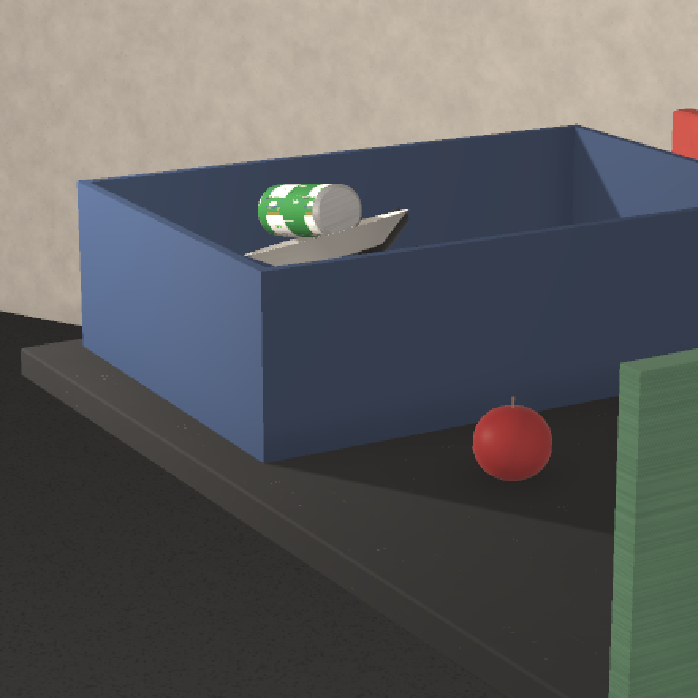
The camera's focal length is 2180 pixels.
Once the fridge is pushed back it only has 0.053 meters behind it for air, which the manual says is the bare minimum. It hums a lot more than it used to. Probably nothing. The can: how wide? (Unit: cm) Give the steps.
Depth ~ 211.4 cm
Edge pixels: (310, 184), (310, 236)
Span in the image = 236 - 184 = 52 px
Physical span = depth * span in the image / focal length = 211.4 * 52 / 2180 = 5.0 cm
